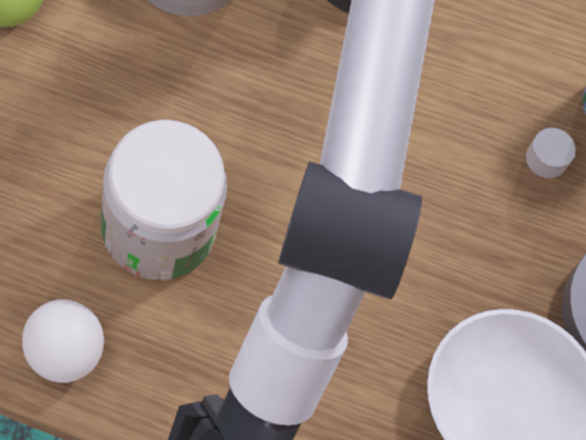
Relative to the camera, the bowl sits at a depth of 48.2 inches.
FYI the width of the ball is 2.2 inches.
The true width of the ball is 2.2 inches.
